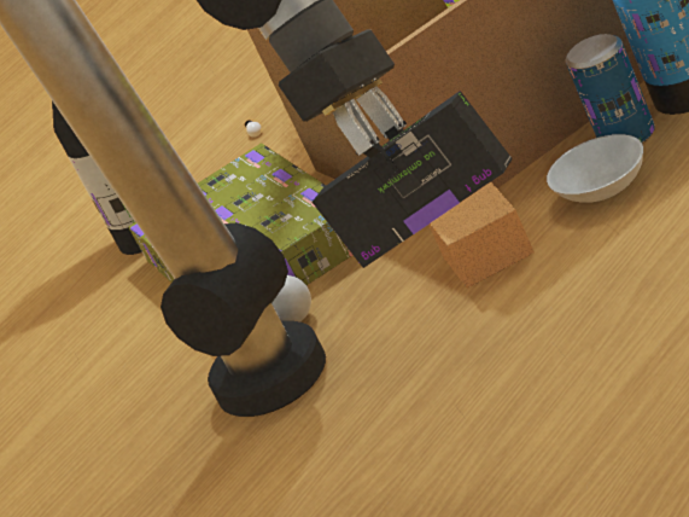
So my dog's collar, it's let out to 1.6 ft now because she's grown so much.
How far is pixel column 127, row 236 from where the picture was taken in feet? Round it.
That's 9 ft.
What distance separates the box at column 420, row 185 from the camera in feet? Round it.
It's about 7 ft away.
